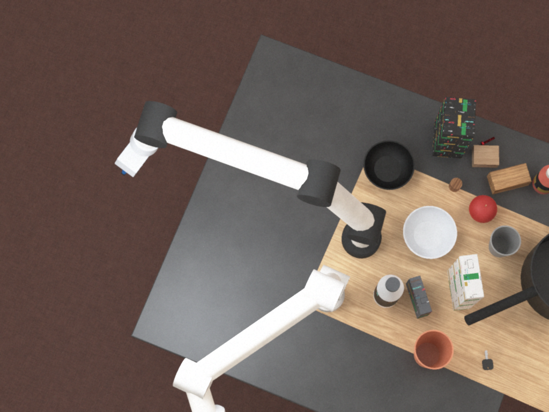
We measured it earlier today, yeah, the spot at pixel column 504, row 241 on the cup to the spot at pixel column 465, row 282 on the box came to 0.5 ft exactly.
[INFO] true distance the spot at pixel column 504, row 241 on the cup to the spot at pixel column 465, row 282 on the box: 0.5 ft
